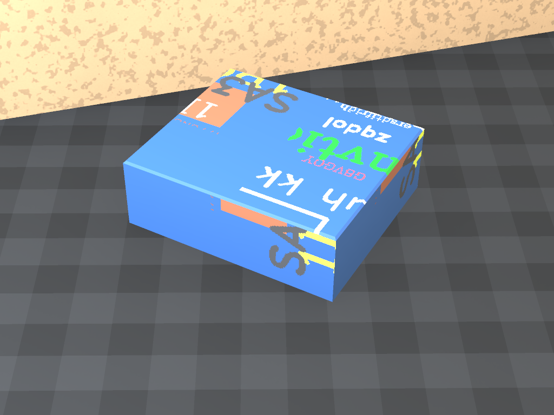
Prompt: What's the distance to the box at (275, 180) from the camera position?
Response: 350 millimeters.

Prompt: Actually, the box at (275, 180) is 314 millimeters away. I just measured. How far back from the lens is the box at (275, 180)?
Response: 314 millimeters.

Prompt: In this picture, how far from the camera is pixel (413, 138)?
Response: 332 millimeters.

